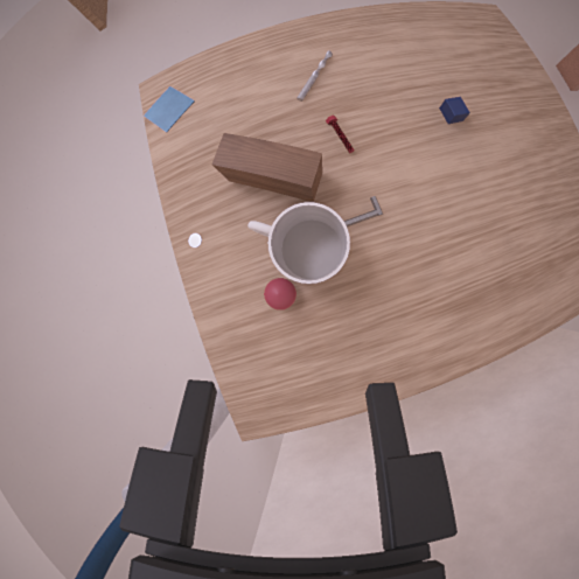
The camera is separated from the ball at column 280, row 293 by 37.2 centimeters.
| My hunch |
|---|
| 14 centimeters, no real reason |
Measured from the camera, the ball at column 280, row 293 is 37.2 centimeters away.
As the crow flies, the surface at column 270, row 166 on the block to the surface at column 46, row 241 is 195.7 centimeters.
